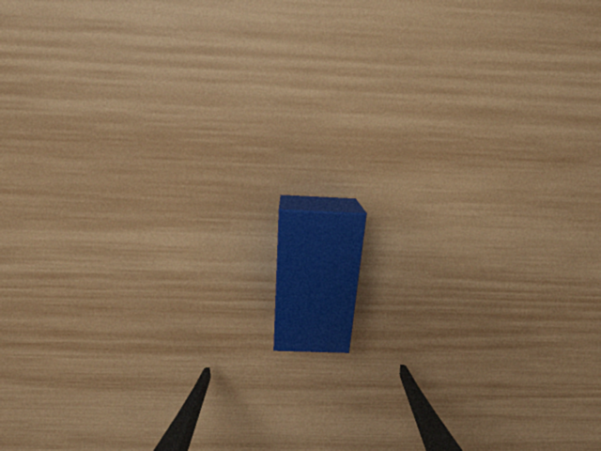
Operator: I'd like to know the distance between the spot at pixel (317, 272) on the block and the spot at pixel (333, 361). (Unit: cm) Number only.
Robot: 6.3
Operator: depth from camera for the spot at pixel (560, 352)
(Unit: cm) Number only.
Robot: 16
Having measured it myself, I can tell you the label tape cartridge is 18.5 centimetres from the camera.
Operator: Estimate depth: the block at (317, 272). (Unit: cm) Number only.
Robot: 11.8
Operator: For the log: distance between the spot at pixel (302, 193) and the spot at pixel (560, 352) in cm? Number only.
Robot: 14.8
